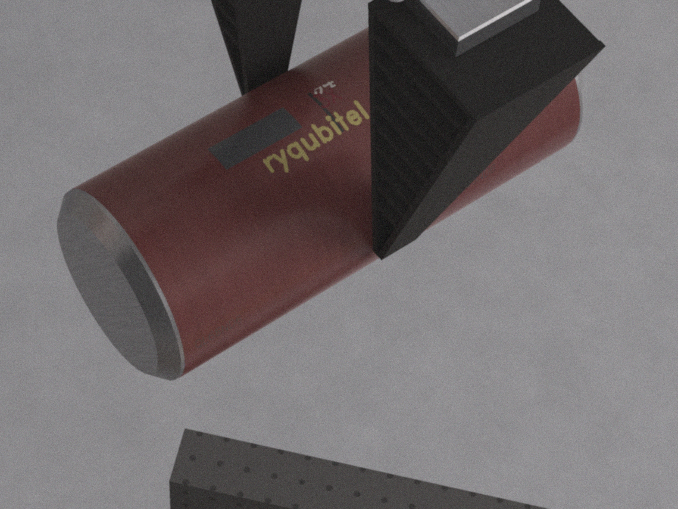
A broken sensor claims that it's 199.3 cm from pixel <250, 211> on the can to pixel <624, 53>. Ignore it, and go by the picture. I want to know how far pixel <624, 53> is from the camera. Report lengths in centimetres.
223.7 cm

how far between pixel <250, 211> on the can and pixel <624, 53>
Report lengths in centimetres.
180.4 cm

